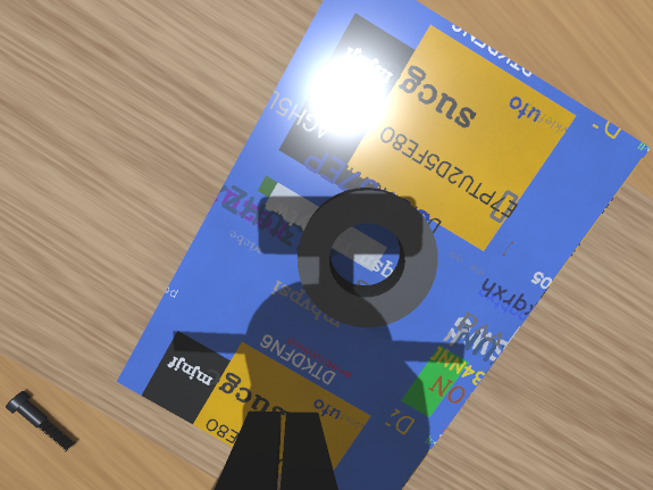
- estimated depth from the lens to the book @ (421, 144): 20.8 centimeters.
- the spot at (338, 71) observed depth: 20.3 centimeters.
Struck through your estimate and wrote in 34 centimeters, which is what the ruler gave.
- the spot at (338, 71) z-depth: 34 centimeters.
